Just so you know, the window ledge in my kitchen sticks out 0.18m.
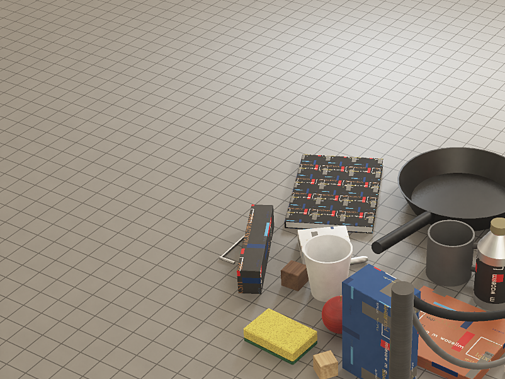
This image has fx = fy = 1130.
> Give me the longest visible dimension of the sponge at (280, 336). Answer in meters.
0.1m.
